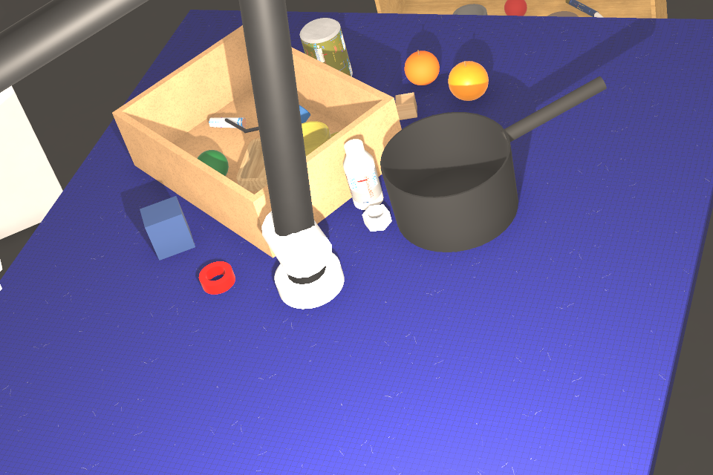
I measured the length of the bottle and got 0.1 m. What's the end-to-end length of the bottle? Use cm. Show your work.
Real size: about 10.0 cm (your figure)
Answer: 10.0 cm
